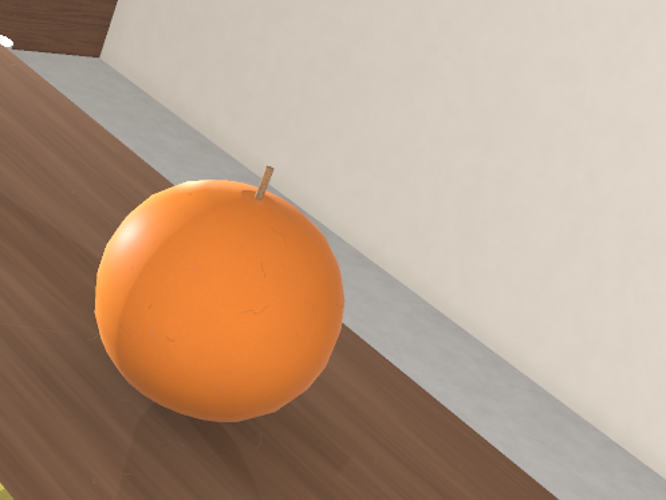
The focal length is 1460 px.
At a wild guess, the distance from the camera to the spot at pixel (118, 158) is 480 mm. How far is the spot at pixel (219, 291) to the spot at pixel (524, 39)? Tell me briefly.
That's roughly 3360 mm.
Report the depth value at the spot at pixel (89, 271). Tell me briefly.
Depth: 509 mm.
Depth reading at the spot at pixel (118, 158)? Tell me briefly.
It's about 623 mm away.
